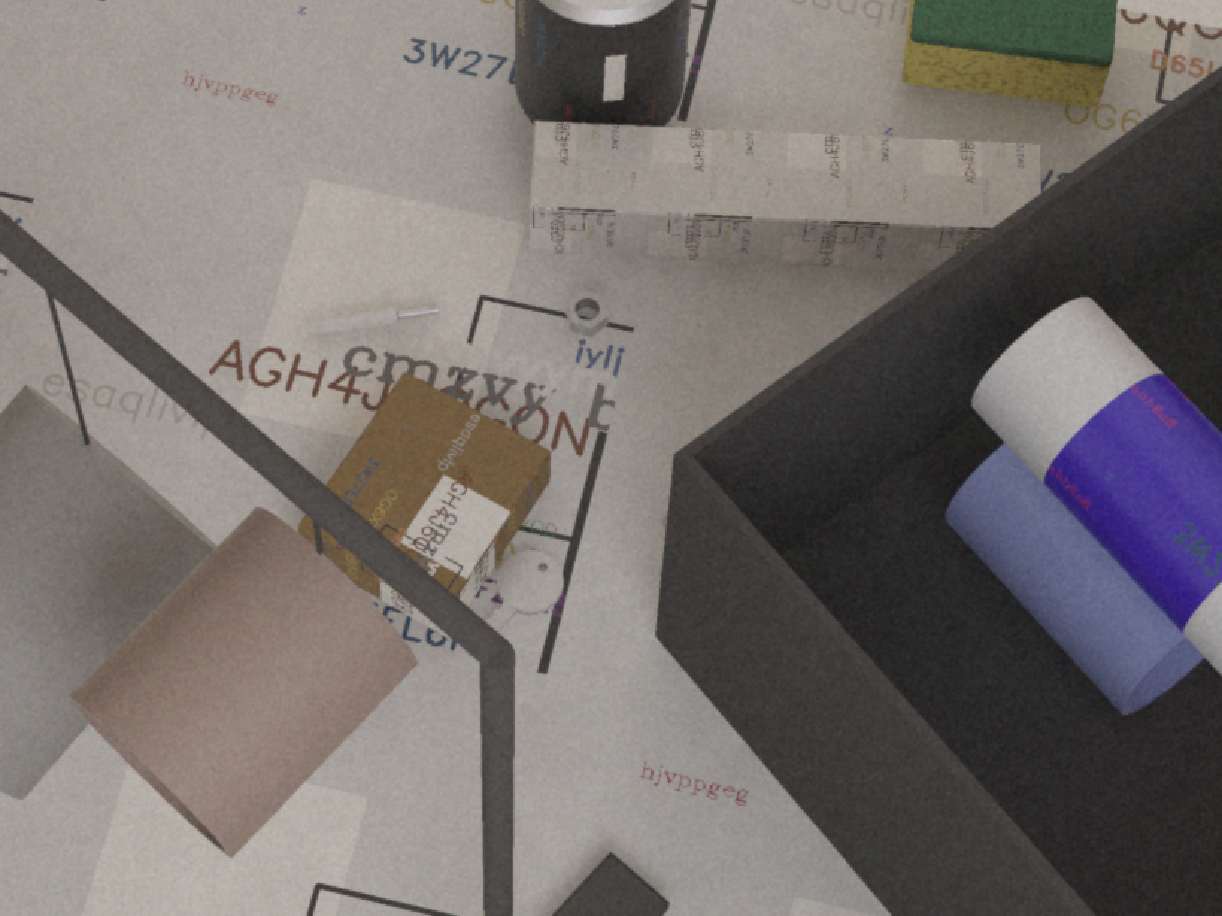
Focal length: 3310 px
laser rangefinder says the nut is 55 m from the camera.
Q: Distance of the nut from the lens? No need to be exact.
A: I think there's been a mix-up: it looks like 55 in, not 55 m.
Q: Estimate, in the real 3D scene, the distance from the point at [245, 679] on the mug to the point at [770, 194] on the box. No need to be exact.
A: Around 19 in.
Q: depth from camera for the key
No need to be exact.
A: Approximately 52 in.
